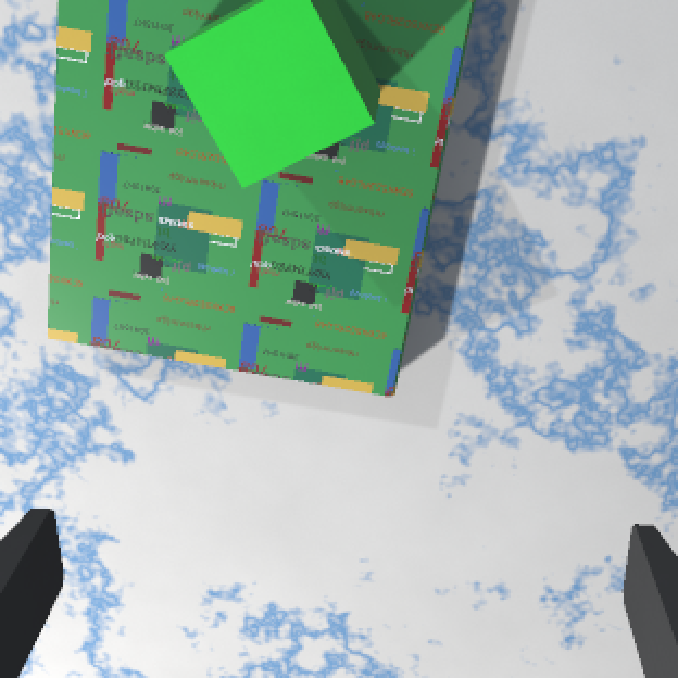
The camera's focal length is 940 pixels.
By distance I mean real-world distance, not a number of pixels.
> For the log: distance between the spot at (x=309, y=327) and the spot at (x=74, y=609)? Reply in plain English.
Straight-line distance, the spot at (x=309, y=327) to the spot at (x=74, y=609): 17.5 cm.
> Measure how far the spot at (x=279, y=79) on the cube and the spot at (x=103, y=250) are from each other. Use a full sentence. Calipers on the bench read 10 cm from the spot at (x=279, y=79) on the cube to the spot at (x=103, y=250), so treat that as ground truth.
A straight line from the spot at (x=279, y=79) on the cube to the spot at (x=103, y=250) would be 10 cm long.
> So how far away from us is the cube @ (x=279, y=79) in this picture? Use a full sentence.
The camera sees the cube @ (x=279, y=79) at a depth of 23.6 cm.
